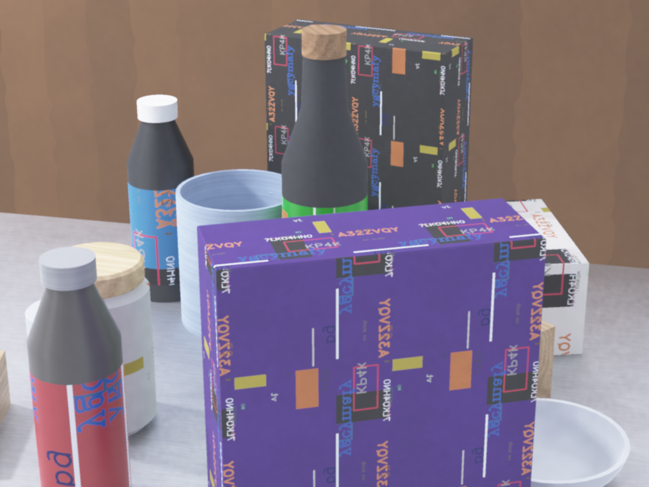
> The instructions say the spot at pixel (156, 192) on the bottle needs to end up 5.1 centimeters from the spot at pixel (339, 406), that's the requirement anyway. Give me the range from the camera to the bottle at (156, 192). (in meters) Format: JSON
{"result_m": 0.991}
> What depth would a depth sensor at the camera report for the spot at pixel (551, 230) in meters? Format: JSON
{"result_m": 0.969}
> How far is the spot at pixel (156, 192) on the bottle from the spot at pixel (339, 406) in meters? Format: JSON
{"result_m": 0.396}
